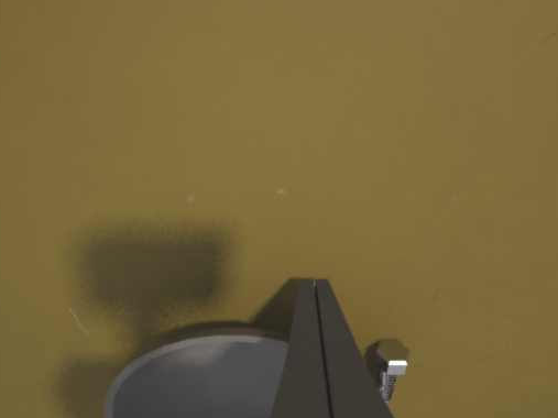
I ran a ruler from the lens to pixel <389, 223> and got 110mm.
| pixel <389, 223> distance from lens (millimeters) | 110 |
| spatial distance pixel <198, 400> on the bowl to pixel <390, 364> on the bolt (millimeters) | 81 |
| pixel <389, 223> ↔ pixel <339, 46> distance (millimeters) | 55 |
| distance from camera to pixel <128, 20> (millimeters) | 83 |
